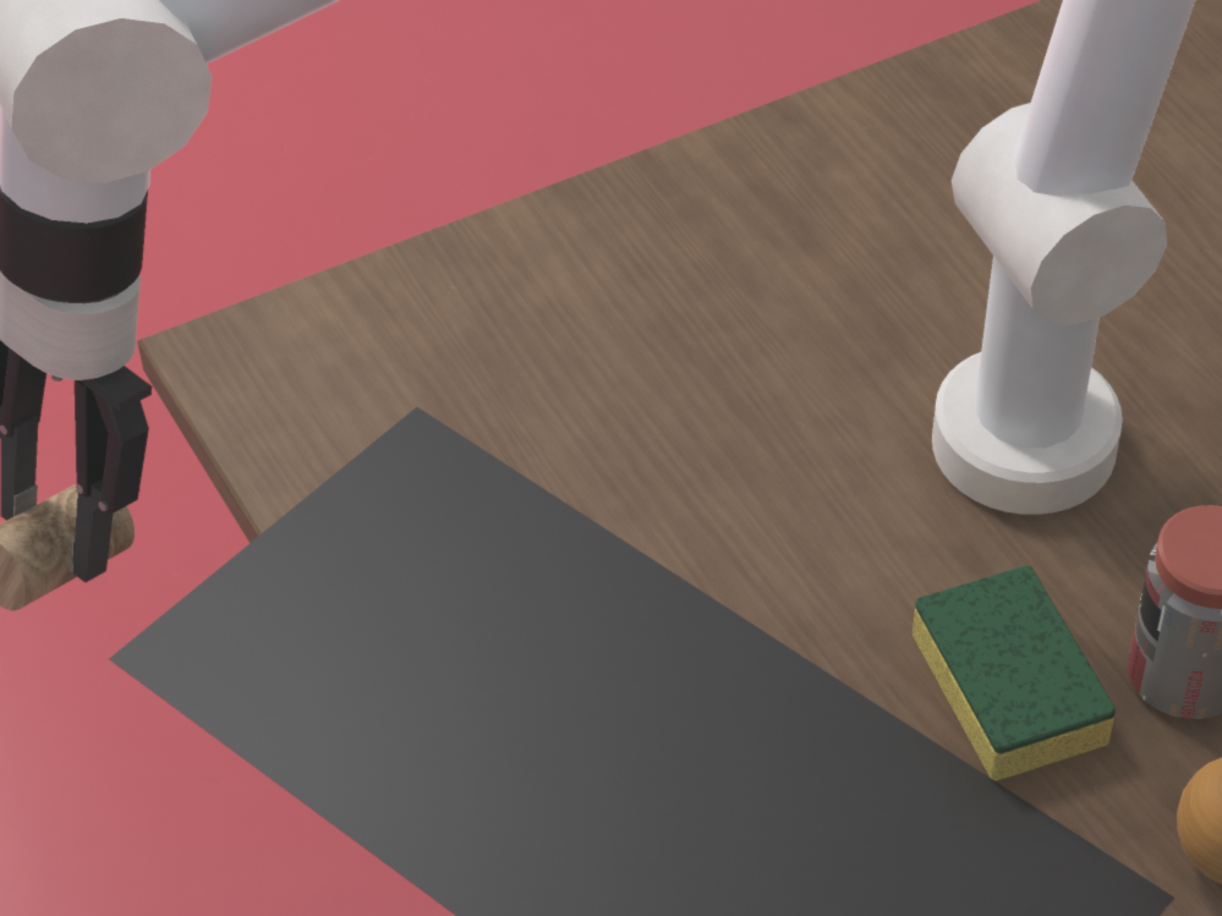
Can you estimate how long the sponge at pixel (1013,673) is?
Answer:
approx. 0.11 metres
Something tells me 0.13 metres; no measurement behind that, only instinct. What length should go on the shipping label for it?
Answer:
approx. 0.11 metres
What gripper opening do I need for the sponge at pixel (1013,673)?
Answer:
approx. 0.07 metres
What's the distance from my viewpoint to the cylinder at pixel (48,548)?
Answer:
approx. 1.27 metres
